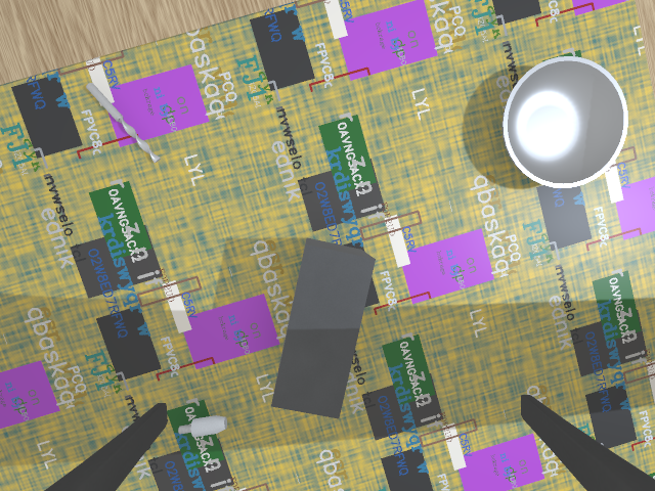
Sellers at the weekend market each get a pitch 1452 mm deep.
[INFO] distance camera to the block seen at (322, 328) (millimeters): 221
